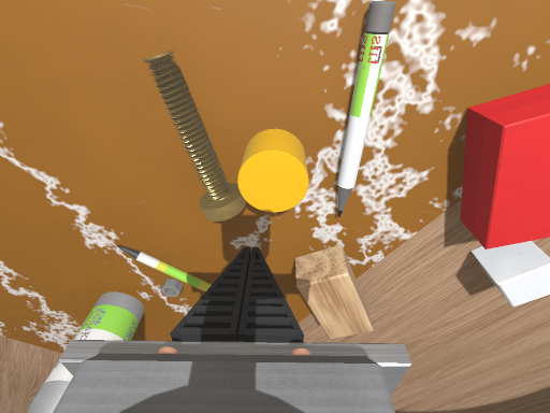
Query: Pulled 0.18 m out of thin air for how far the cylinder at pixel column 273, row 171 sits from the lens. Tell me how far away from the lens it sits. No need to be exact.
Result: Around 0.15 m.
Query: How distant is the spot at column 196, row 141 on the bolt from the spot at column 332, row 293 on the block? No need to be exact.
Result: Around 0.15 m.
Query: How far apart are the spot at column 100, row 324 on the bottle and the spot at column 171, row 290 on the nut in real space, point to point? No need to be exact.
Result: Around 0.06 m.
